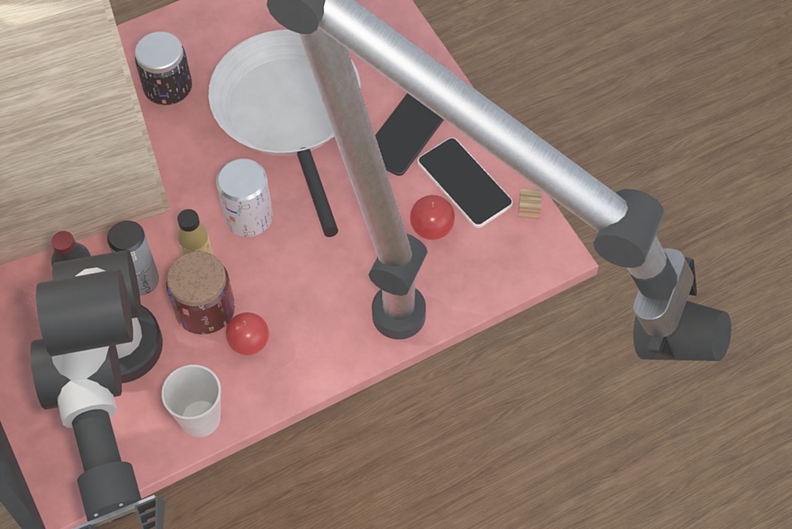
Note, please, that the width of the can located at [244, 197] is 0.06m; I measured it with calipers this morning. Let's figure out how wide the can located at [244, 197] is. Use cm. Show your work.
Real size = 6.0 cm (from the question)
There's nothing to calculate: the width is 6.0 cm.
